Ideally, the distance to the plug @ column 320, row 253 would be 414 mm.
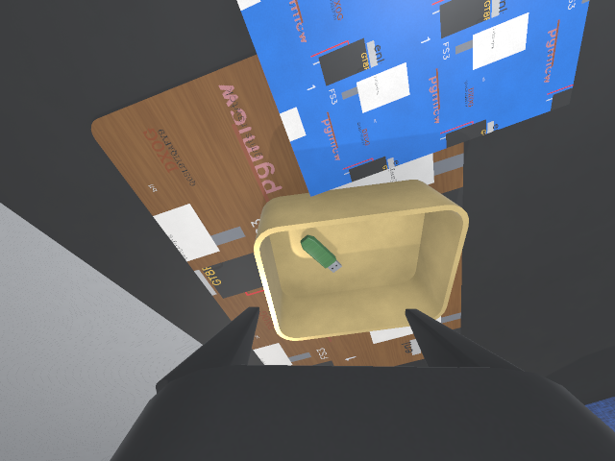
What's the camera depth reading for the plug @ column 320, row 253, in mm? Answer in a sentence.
I'd estimate 241 mm.
